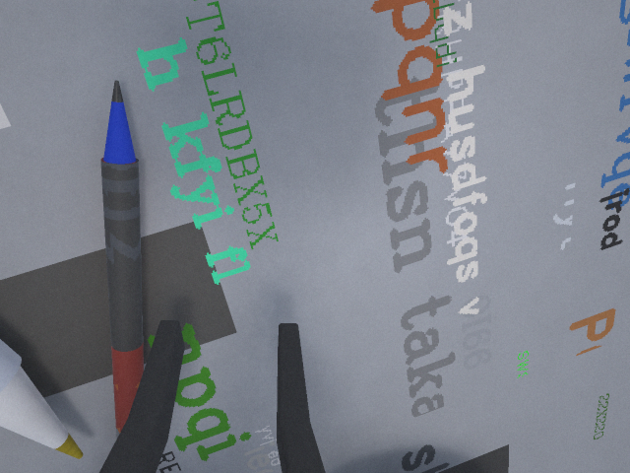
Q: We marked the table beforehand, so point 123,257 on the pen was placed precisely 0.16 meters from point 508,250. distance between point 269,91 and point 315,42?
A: 0.021 meters.
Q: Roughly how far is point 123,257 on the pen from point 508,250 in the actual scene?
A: 0.16 meters.
